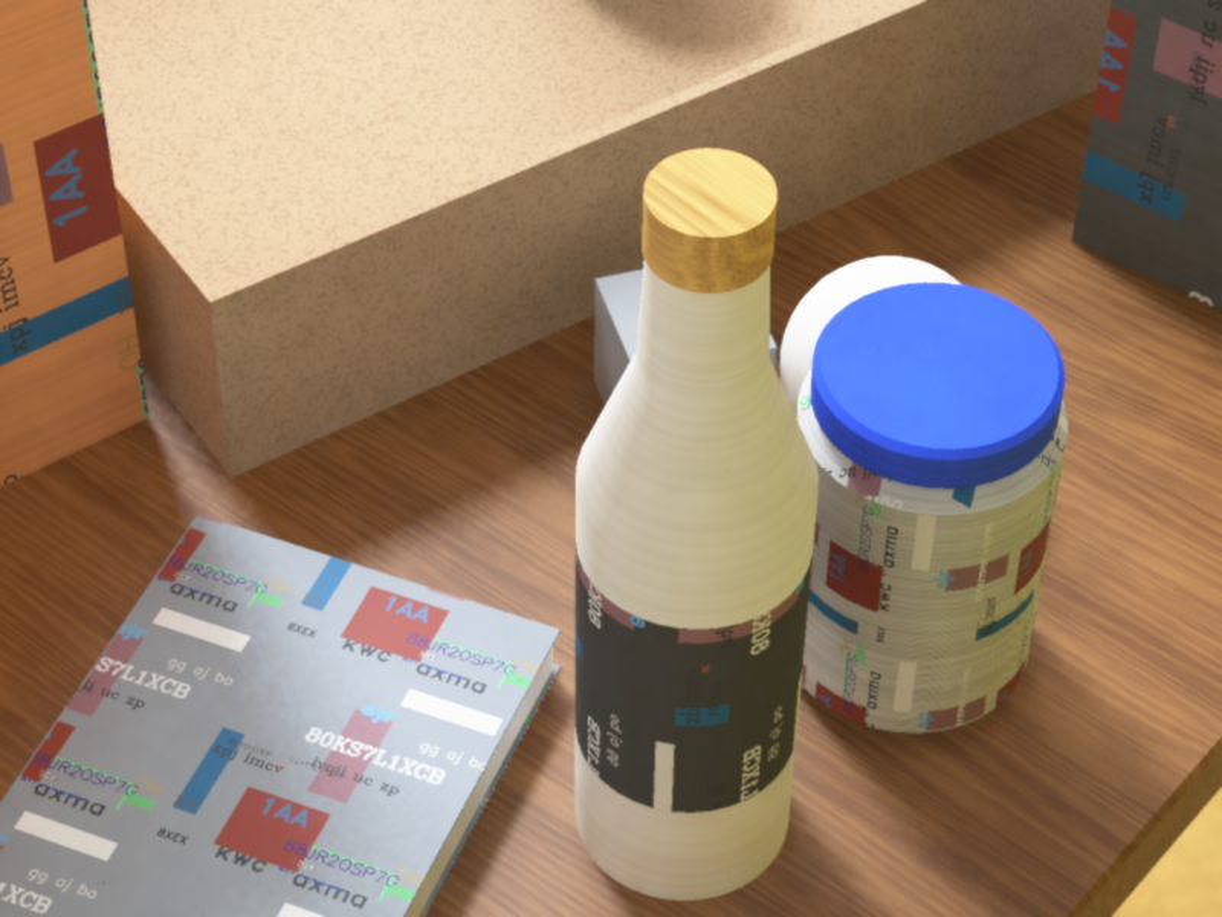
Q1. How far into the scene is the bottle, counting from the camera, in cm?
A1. ~70.5 centimeters

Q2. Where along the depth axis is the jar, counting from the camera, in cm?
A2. ~77.3 centimeters

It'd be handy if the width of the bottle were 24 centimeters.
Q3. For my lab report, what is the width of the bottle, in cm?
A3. ~5.8 centimeters

